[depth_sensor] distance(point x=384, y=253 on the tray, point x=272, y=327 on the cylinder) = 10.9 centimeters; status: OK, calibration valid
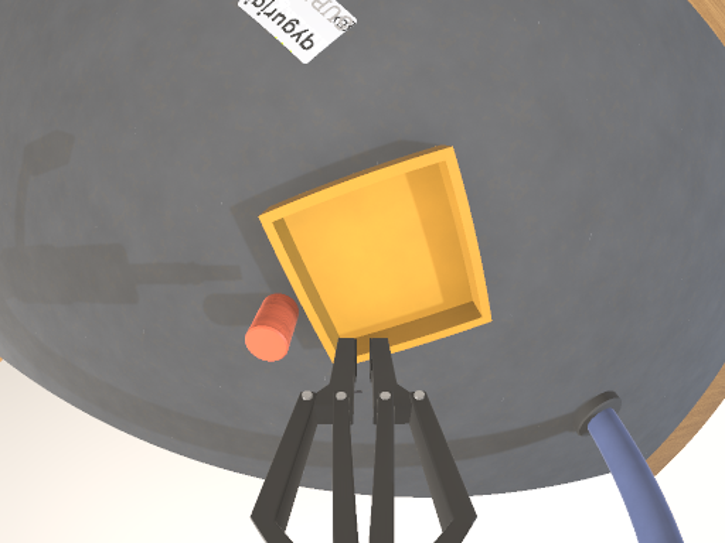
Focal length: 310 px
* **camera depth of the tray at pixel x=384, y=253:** 26.2 centimeters
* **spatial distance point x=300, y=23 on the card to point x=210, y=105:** 9.7 centimeters
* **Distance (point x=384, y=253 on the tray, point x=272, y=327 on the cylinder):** 10.9 centimeters
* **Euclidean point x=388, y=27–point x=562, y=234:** 23.7 centimeters
